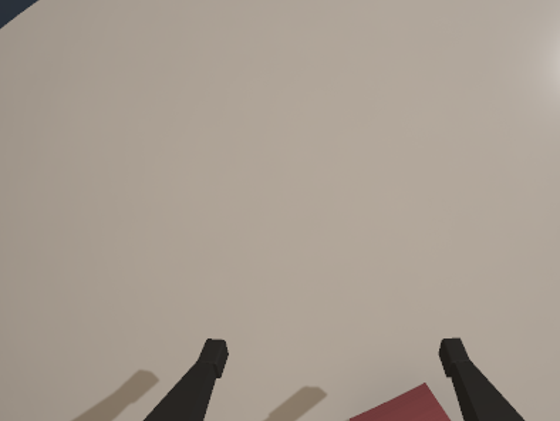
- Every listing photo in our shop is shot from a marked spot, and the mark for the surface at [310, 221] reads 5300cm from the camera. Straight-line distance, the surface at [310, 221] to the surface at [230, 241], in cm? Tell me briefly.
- Somewhere around 4.2cm.
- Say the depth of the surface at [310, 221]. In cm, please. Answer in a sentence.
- 5300cm can't be right. It looks like about 17.7cm.
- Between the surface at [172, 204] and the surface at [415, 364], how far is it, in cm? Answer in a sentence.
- It comes to 15.5cm.
